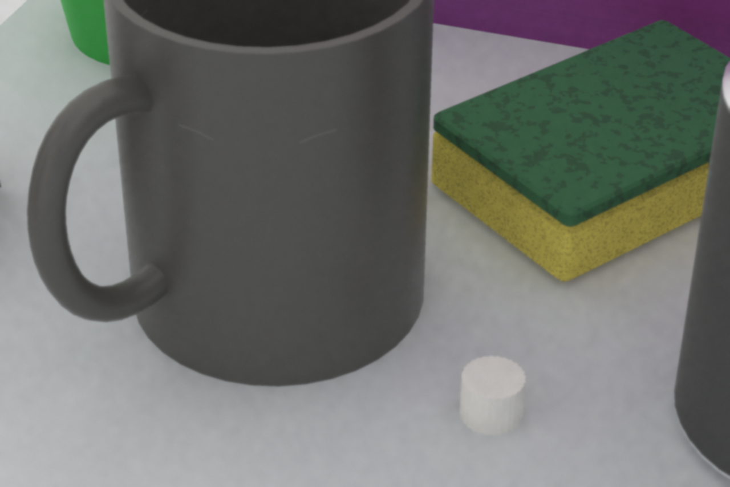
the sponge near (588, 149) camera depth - 53.5 cm
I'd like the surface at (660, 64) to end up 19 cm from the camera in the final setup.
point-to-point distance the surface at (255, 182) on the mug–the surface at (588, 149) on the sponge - 13.1 cm
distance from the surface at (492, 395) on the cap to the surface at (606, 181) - 8.9 cm
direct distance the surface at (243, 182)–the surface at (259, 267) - 2.8 cm
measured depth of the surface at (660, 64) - 57.4 cm
